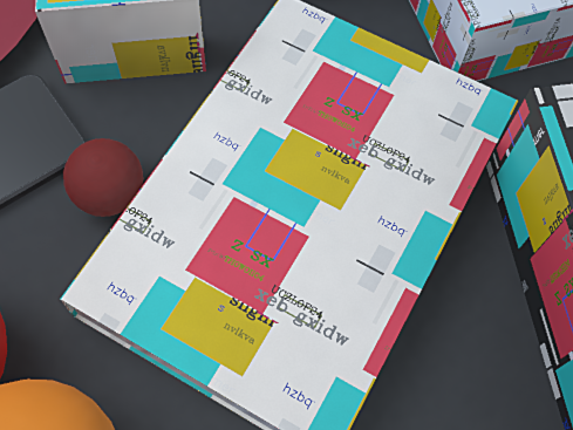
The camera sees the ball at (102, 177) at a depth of 39.3 cm.
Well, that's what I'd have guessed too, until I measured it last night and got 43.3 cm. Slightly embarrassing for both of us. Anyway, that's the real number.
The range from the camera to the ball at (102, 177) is 43.3 cm.
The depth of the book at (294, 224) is 43.8 cm.
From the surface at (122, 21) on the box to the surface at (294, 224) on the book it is 16.4 cm.
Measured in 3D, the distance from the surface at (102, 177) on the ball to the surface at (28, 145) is 7.9 cm.
